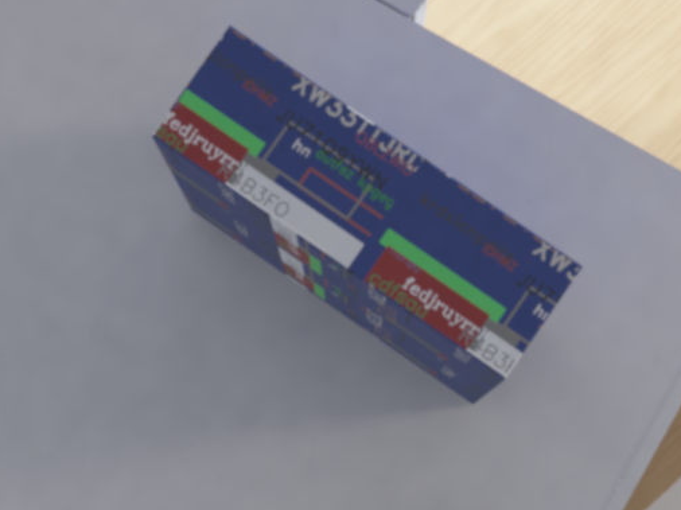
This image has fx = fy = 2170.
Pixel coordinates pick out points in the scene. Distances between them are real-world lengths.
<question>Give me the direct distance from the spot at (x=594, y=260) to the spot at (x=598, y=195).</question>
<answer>Approximately 3.2 cm</answer>
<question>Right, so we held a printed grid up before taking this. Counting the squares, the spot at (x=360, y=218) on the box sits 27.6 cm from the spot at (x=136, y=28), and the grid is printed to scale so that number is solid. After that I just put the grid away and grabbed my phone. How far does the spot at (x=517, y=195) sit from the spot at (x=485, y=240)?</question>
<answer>Approximately 22.8 cm</answer>
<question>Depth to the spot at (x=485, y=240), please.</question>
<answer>Approximately 84.2 cm</answer>
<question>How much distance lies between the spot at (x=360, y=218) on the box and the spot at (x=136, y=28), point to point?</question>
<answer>27.6 cm</answer>
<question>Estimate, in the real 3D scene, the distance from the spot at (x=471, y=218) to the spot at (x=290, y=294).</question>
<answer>Approximately 23.4 cm</answer>
